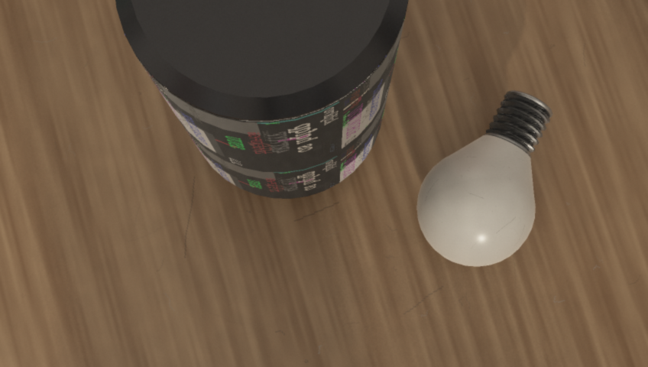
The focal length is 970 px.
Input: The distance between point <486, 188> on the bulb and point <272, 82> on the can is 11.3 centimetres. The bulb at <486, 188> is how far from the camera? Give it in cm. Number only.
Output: 31.5
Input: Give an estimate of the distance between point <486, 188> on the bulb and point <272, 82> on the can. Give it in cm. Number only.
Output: 11.3
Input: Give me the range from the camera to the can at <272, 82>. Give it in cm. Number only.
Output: 22.5
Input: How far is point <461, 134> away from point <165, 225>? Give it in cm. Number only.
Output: 11.3
